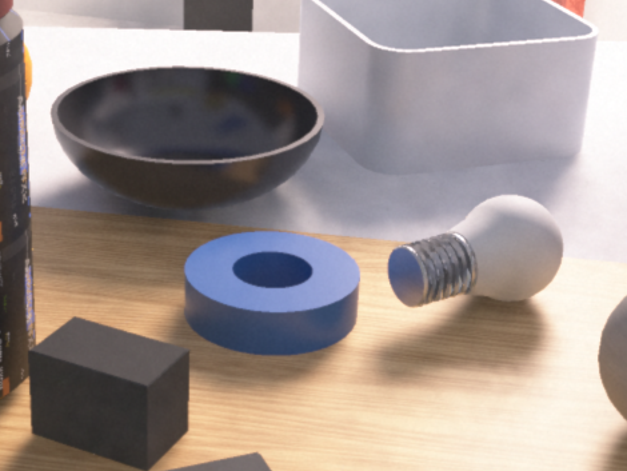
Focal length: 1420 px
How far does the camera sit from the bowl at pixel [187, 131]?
0.71m.

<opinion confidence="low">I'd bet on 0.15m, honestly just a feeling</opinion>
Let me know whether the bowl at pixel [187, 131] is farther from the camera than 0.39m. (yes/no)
Yes

